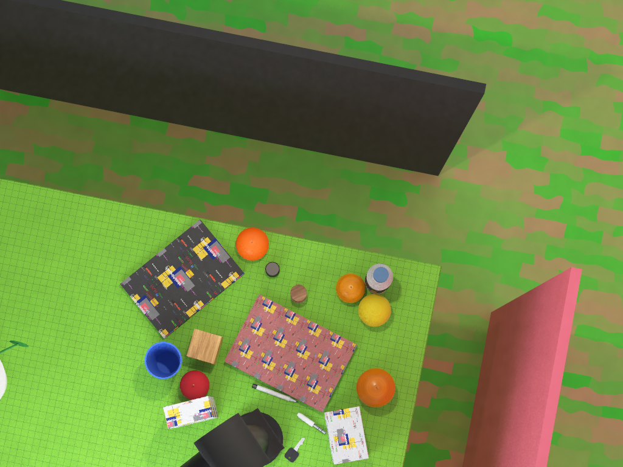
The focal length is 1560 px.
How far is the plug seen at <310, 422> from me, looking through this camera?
3.13 m.
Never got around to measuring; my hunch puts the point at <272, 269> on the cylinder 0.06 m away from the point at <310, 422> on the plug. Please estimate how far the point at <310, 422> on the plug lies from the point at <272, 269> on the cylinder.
0.32 m.
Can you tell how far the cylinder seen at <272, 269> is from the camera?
3.15 m.
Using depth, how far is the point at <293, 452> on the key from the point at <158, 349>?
0.34 m.
